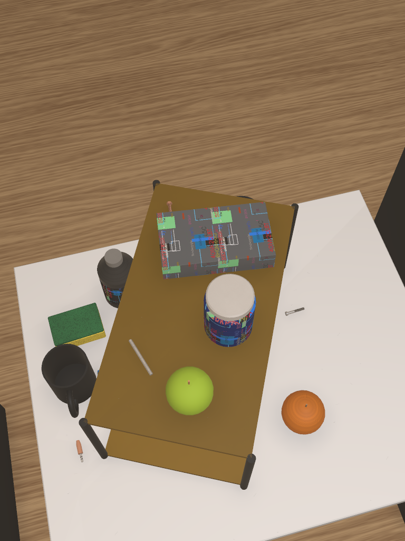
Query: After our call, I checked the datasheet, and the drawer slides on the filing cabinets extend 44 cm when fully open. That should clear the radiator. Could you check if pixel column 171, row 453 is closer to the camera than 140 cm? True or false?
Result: True.
